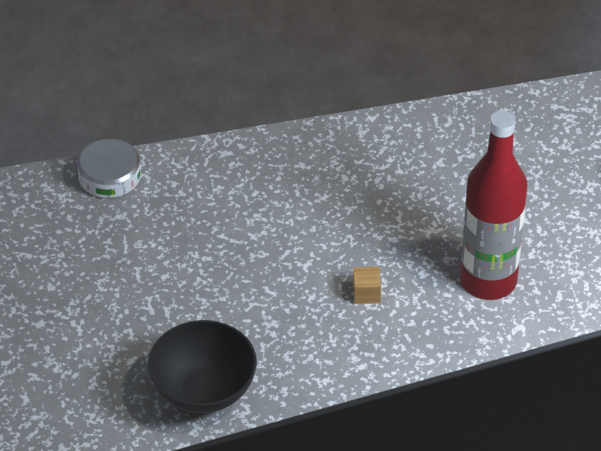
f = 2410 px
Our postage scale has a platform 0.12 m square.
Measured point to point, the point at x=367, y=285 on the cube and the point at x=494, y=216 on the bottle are 0.2 m apart.
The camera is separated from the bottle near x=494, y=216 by 3.04 m.
